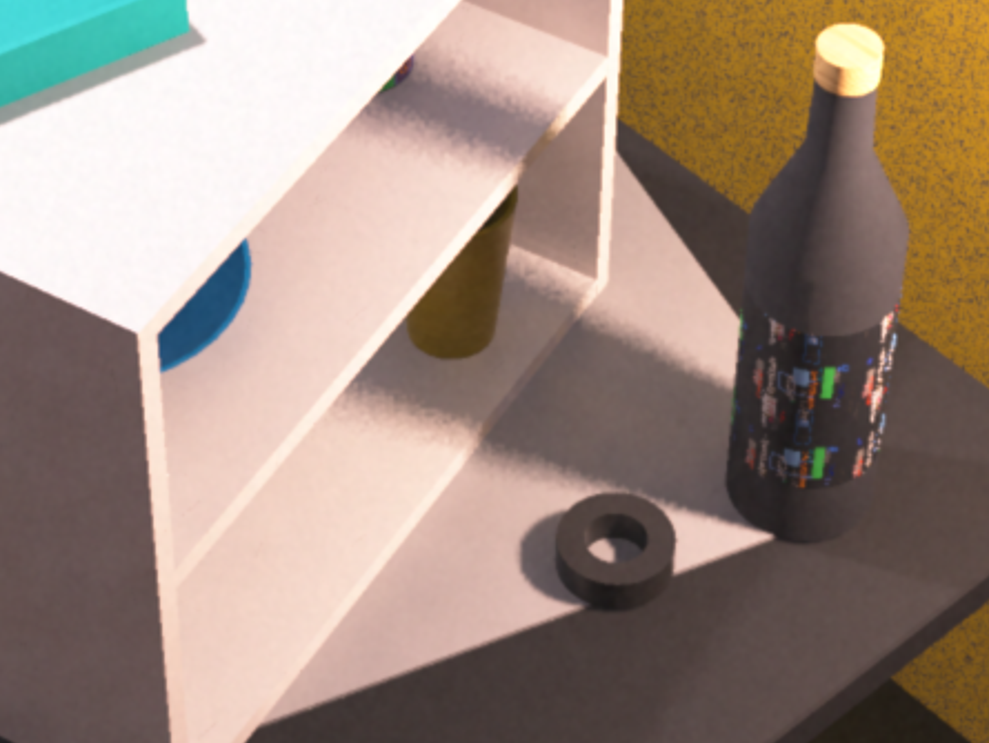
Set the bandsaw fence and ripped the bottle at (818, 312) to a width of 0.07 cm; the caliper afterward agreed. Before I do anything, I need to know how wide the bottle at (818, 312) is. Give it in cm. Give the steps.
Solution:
0.07 cm can't be right, so I'll go by the picture.
Depth ≈ 162.4 cm
Edges: (746, 273), (900, 291)
Size in the image = √((900 - 746)² + (291 - 273)²) = 155 px
Focal length ≈ 3410 px
Physical size = depth × size in the image / focal length = 162.4 × 155 / 3410 = 7.4 cm
